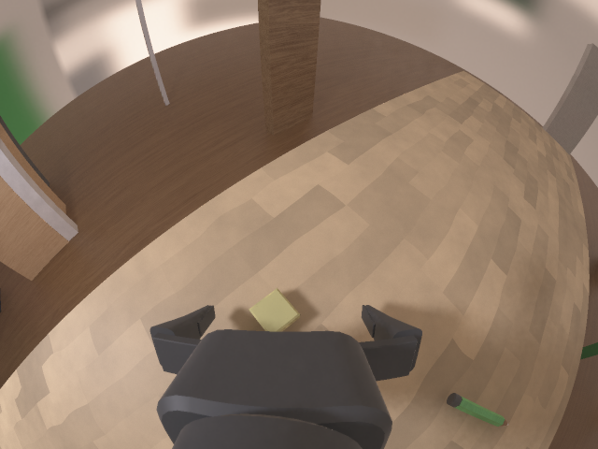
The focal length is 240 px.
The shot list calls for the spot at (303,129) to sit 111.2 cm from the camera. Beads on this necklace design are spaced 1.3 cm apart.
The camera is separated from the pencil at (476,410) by 10.9 cm.
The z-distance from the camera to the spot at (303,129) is 130.7 cm.
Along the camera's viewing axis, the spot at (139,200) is 101.1 cm out.
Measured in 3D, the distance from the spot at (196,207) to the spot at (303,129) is 75.2 cm.
